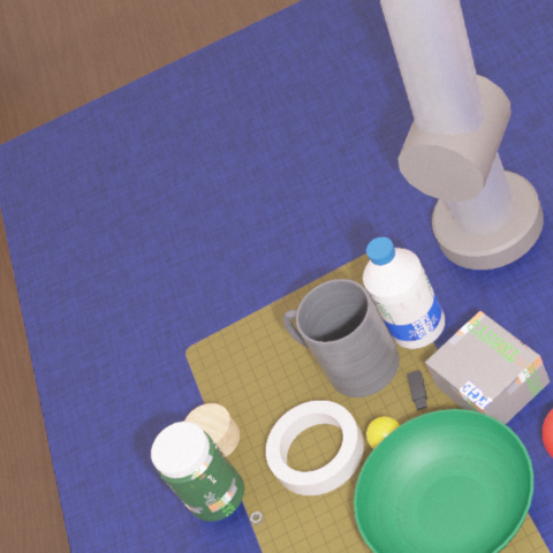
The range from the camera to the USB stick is 1.63 m.
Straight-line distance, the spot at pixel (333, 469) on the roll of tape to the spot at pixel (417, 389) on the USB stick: 0.13 m.
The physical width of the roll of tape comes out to 0.1 m.
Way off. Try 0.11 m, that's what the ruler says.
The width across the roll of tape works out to 0.11 m.
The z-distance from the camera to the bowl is 1.63 m.
